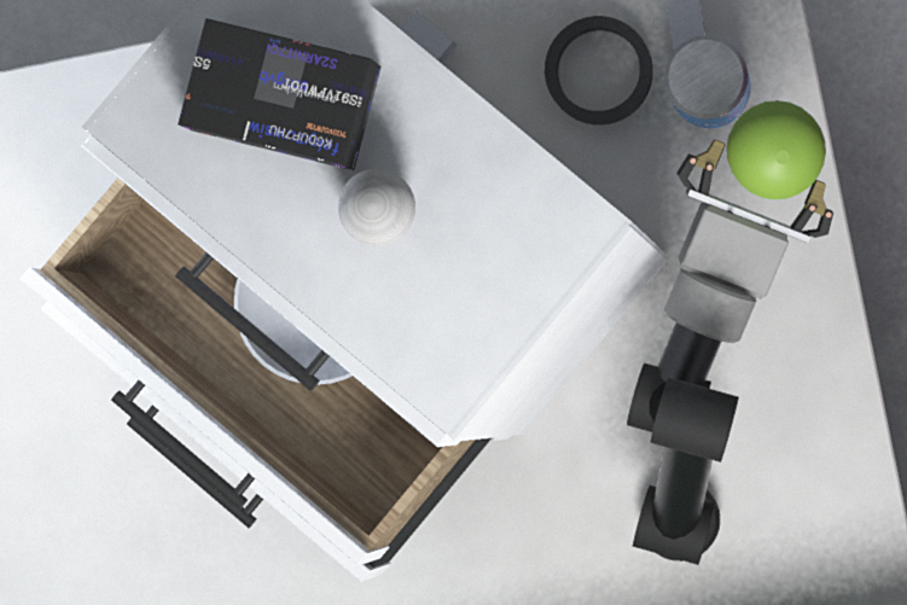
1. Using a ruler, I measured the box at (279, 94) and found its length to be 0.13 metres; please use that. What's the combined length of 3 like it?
0.39 metres.
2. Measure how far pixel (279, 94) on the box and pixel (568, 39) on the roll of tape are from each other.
0.62 metres.
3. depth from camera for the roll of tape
2.97 metres.
